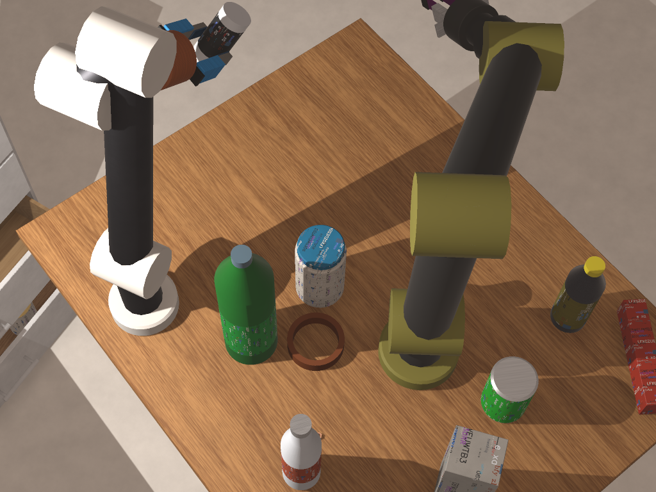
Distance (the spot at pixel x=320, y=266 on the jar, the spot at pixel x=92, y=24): 0.55 m
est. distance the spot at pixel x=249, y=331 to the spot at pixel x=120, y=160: 0.35 m
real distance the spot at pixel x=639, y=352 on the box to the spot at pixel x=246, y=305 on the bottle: 0.65 m
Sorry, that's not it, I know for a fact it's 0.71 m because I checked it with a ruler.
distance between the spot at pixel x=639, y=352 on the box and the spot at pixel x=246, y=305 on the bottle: 0.71 m
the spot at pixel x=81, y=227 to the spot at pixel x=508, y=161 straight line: 0.91 m
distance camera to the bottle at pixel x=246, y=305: 1.67 m
